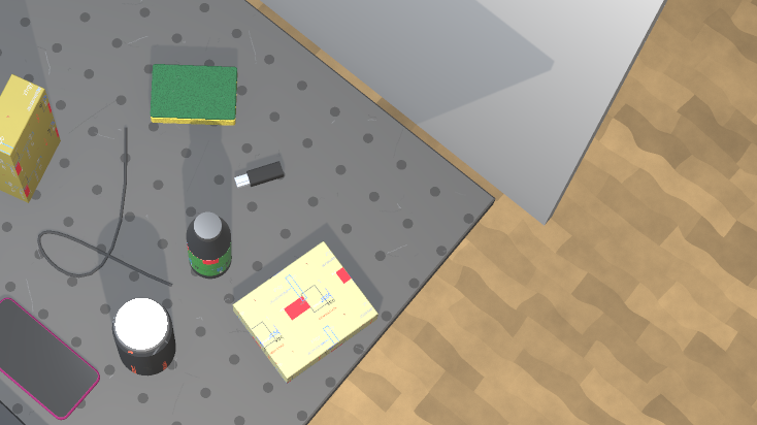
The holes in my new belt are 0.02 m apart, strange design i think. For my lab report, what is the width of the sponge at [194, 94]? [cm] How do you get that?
Distance from the camera ≈ 241.8 cm
Edge pixels: (152, 93), (235, 96)
Size in pixels = √((235 - 152)² + (96 - 93)²) = 83 px
Focal length ≈ 2100 px
Physical size = distance from the camera × size in pixels / focal length = 241.8 × 83 / 2100 = 9.6 cm
